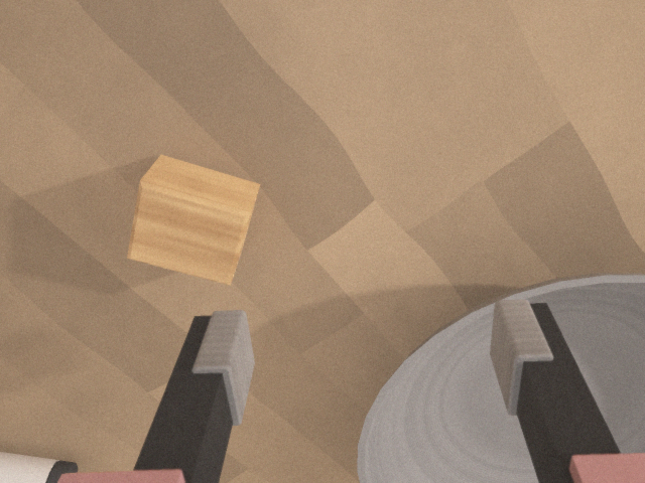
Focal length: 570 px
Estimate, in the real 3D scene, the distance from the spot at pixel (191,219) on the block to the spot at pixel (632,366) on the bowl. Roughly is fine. 20 cm
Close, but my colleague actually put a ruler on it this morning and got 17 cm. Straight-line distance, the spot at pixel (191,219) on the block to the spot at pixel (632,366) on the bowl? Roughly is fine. 17 cm
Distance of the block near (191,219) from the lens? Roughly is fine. 16 cm
